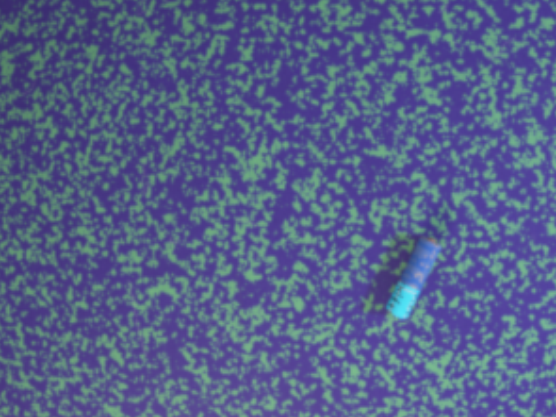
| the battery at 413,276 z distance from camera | 366 millimeters |
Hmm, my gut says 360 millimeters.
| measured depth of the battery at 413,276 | 366 millimeters |
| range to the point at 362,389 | 393 millimeters |
